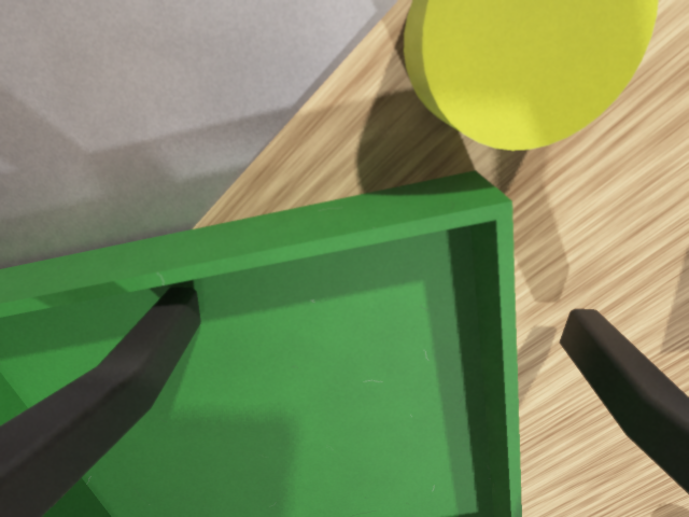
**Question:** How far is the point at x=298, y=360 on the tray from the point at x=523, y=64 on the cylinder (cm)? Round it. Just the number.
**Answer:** 8

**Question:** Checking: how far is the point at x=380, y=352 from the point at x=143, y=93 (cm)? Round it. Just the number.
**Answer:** 8

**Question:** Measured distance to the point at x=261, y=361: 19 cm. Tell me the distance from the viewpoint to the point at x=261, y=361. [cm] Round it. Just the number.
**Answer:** 19

